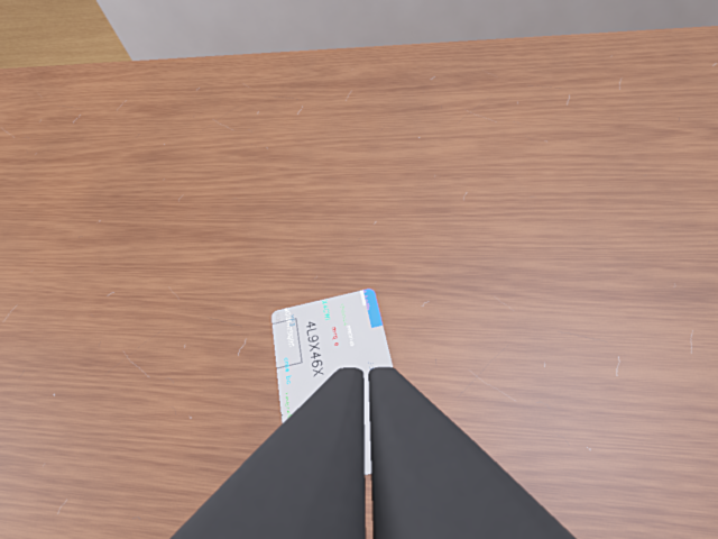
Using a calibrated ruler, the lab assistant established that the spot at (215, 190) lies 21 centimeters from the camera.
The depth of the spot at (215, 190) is 21 centimeters.
